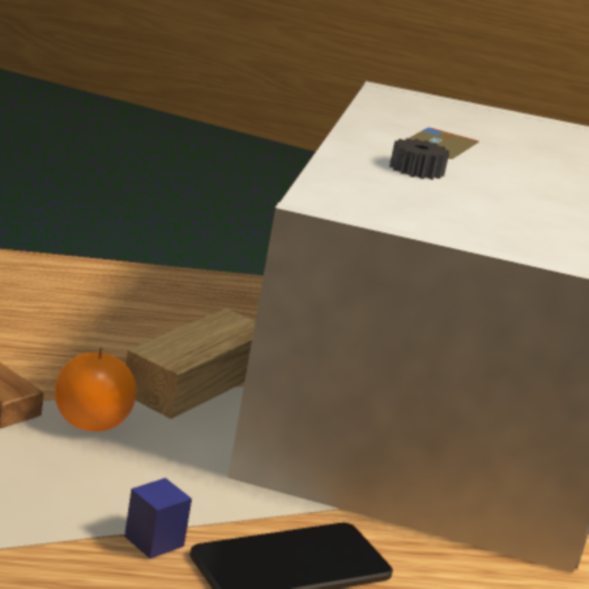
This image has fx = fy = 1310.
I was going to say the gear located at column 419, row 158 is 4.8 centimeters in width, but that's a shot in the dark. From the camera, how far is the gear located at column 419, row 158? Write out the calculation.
Real span ≈ 4.9 cm
Edge pixels: (391, 153), (446, 165)
Apparent span = √((446 − 391)² + (165 − 153)²) = 56 px
Depth = focal length × real span ÷ apparent span = 1310 × 4.9 ÷ 56 = 114.6 cm
